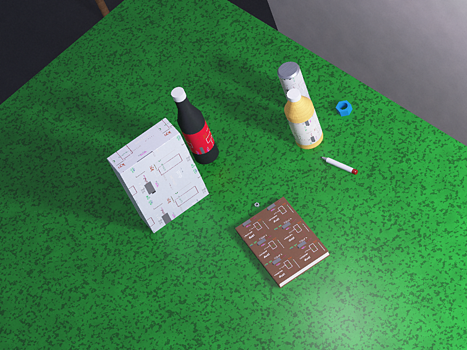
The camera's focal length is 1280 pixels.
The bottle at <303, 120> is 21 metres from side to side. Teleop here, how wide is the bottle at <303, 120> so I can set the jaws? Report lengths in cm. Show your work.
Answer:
21 metres can't be right, so I'll go by the picture.
Distance from the camera ~ 289.4 cm
Edges: (289, 123), (316, 113)
Size in the image = sqrt((316 - 289)**2 + (123 - 113)**2) = 29 px
Actual size = distance from the camera * size in the image / focal length = 289.4 * 29 / 1280 = 6.6 cm
